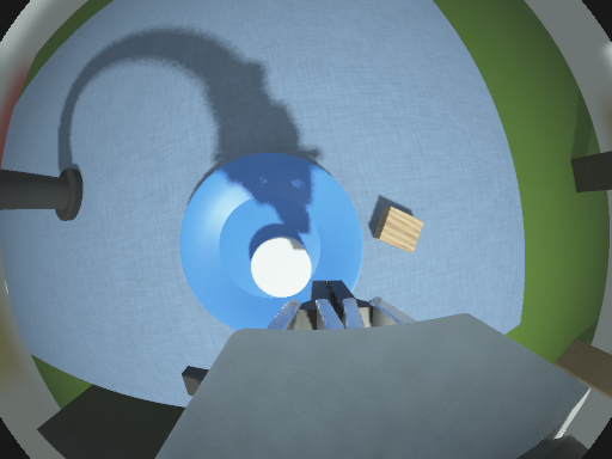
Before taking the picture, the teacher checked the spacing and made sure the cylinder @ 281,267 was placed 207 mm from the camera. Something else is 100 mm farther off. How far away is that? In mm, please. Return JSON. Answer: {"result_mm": 307}
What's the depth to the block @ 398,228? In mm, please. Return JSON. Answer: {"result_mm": 210}
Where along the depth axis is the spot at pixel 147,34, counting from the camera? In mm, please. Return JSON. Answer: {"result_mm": 218}
